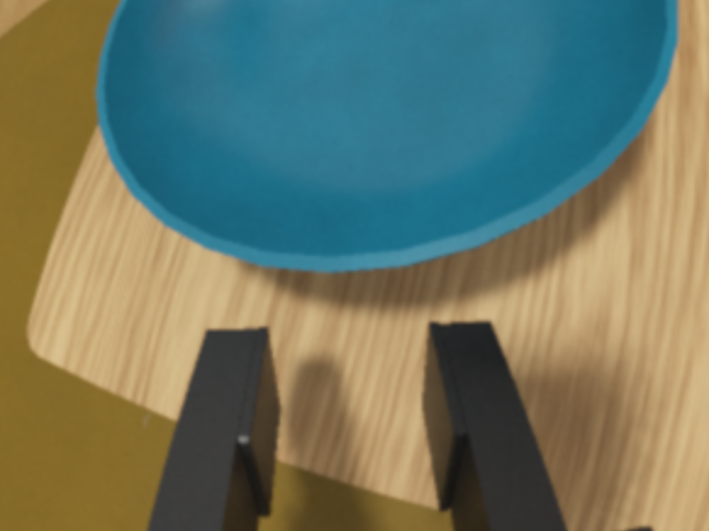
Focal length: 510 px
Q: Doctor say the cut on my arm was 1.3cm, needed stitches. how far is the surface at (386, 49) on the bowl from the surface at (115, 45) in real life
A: 8.9cm.
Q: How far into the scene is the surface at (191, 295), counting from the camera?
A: 16.2cm.
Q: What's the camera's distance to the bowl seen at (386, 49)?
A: 16.3cm.
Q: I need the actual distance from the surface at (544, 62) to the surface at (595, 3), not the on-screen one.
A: 2.5cm.
